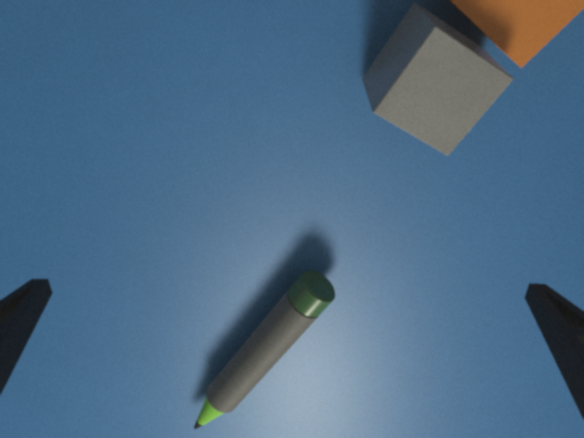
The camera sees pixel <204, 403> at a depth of 285 mm.
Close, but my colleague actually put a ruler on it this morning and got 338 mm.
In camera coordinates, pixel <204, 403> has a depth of 338 mm.
